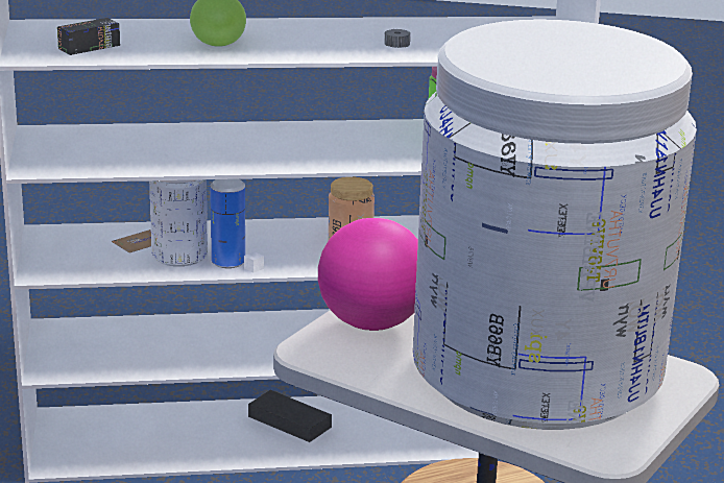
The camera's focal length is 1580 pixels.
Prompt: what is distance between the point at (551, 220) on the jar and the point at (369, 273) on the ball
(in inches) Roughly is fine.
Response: Approx. 4 inches.

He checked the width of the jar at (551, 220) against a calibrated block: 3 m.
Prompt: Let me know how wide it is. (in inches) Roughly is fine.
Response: About 3 inches, going by the photo. Is 3 m a typo?

